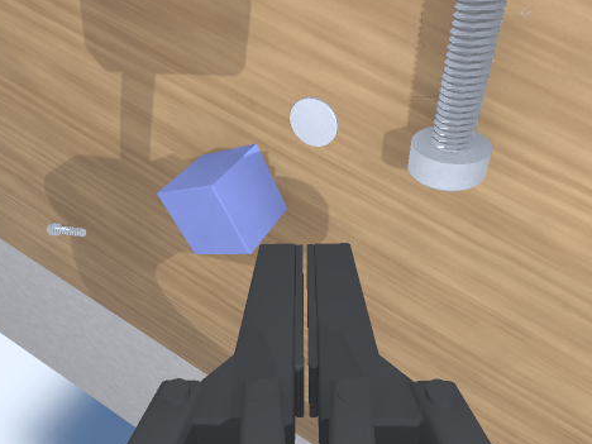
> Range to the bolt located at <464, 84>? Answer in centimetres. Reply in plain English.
Depth: 15 cm.
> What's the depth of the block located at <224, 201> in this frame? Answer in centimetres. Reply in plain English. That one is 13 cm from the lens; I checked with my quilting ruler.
It's 13 cm away.
